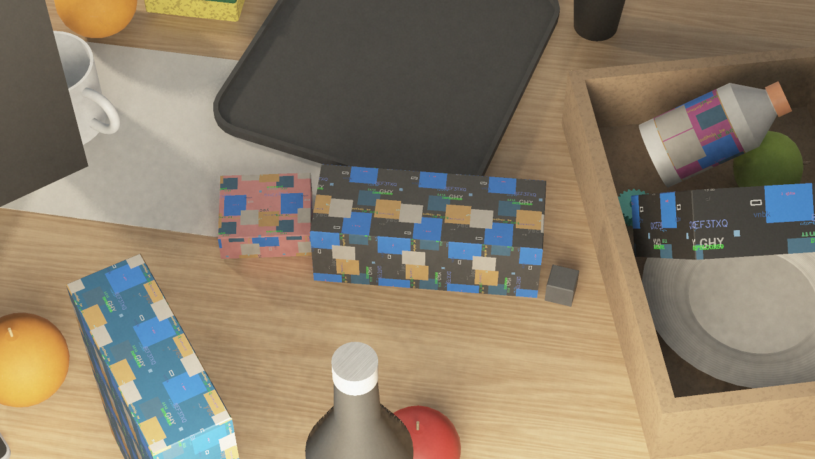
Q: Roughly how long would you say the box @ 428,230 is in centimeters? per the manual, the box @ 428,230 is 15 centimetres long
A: 15
